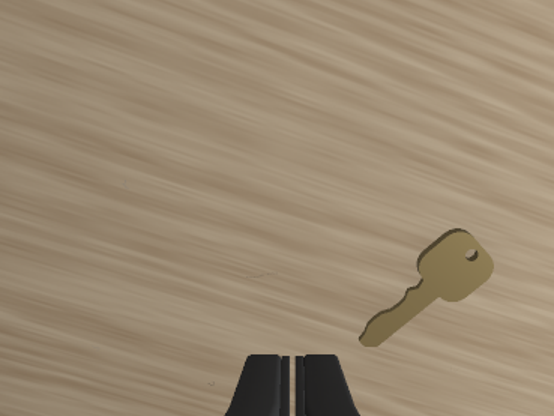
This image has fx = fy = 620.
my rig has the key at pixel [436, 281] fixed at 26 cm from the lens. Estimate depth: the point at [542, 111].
24.4 cm
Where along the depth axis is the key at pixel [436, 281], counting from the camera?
26 cm
